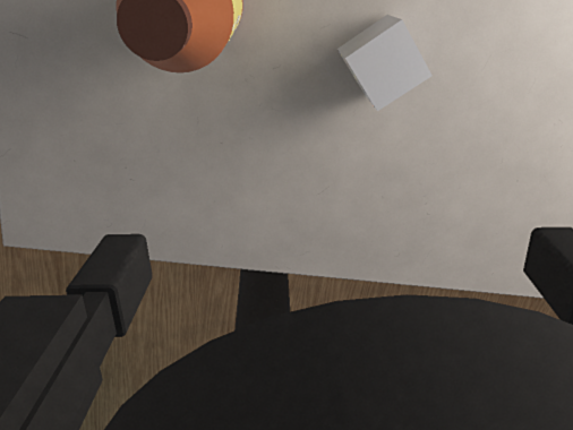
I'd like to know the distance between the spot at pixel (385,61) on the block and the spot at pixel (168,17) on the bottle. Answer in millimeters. 186 mm
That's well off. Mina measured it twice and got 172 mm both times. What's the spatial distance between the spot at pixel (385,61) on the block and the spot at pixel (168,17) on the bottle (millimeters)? 172 mm
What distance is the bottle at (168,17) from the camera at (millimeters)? 192 mm
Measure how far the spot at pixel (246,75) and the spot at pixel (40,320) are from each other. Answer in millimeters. 308 mm
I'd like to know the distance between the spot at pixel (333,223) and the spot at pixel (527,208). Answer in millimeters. 171 mm
